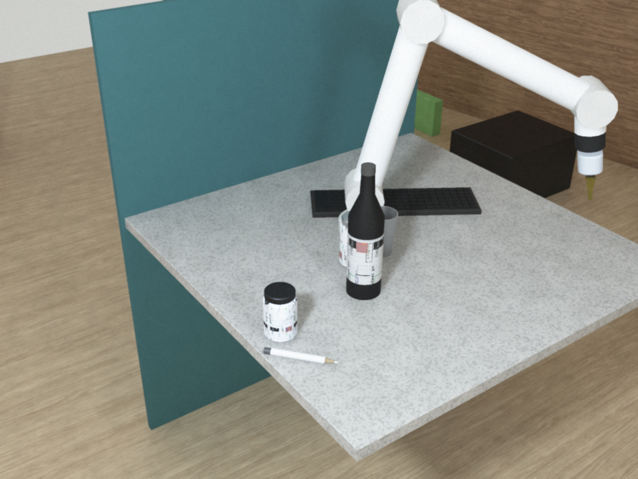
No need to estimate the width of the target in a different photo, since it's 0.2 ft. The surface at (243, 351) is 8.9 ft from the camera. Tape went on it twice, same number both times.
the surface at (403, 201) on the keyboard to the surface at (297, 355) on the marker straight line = 2.5 ft
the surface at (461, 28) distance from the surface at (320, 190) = 2.2 ft
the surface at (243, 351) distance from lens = 8.9 ft
